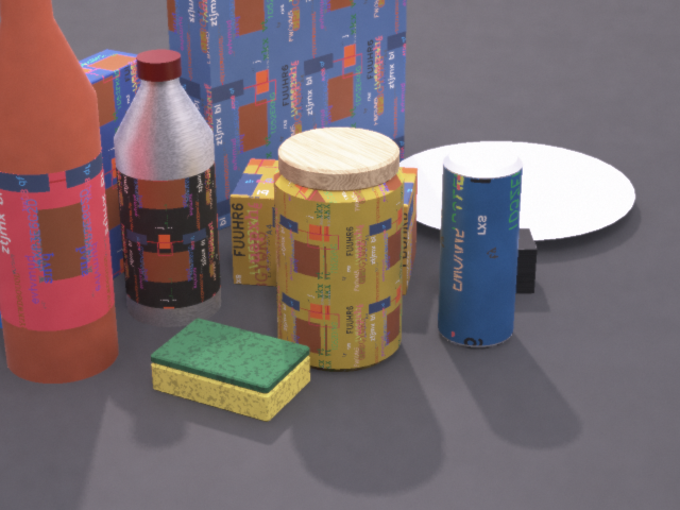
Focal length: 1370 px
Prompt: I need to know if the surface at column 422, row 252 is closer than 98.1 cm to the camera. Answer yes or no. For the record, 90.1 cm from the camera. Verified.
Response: yes

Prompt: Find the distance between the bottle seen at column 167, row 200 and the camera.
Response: 77.6 cm

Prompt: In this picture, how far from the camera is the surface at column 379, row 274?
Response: 74 cm

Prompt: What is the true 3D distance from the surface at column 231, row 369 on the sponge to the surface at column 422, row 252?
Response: 21.9 cm

